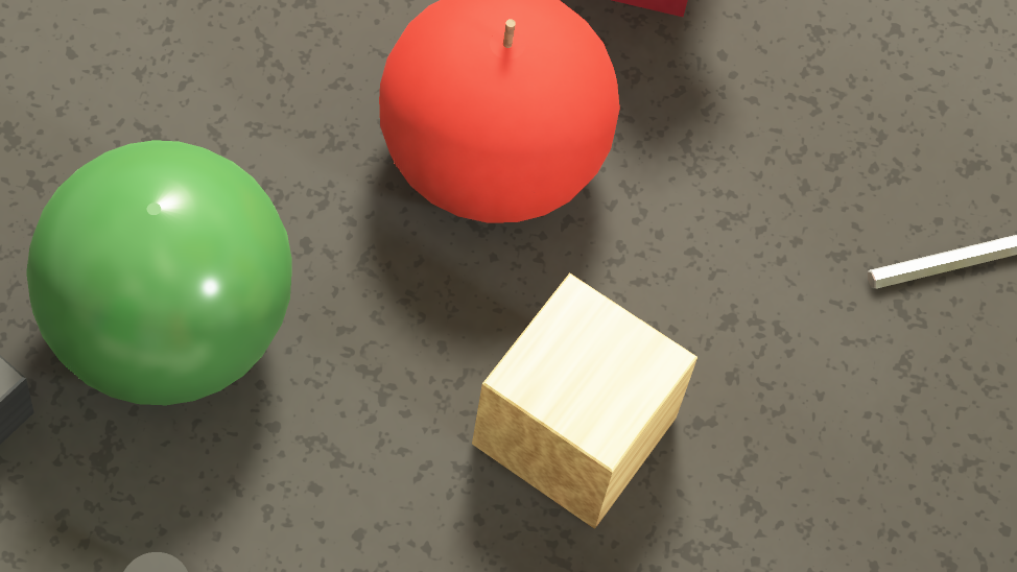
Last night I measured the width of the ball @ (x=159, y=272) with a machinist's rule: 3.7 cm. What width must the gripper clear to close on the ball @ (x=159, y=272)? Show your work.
True size ≈ 3.7 cm (your figure)
No estimate is needed, so the answer is 3.7 cm.
